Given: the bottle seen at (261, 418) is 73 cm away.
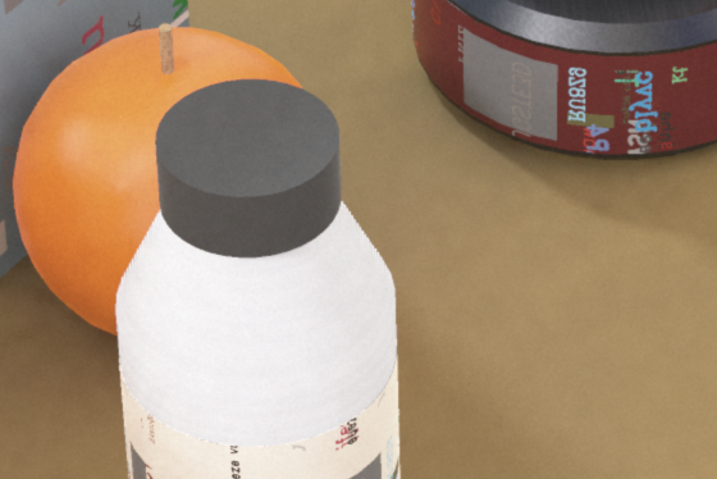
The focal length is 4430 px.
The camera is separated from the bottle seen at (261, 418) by 73 cm.
